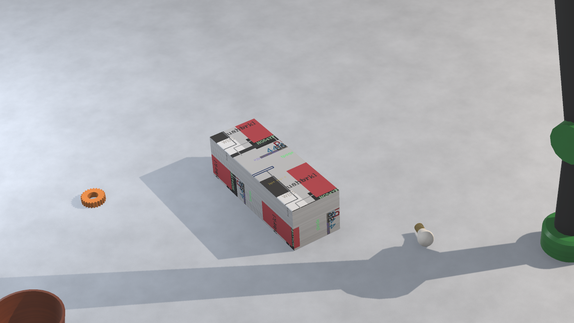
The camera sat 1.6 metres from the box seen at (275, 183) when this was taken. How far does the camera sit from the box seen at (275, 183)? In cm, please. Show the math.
Depth = 160.0 cm (as stated)
So the depth is 160.0 cm.
